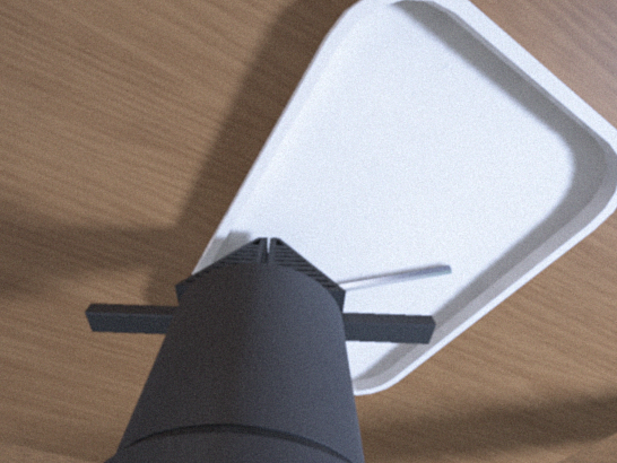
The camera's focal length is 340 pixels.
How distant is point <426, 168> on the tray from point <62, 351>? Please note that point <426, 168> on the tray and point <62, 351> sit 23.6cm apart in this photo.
23.6cm

